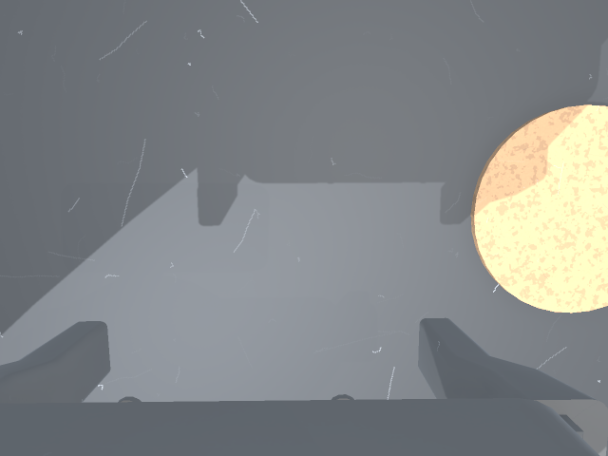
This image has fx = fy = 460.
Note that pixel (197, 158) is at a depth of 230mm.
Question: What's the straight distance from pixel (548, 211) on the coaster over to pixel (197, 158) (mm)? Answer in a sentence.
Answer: The segment joining pixel (548, 211) on the coaster and pixel (197, 158) has a length of 177mm.

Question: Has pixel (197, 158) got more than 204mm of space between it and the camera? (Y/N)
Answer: Y.

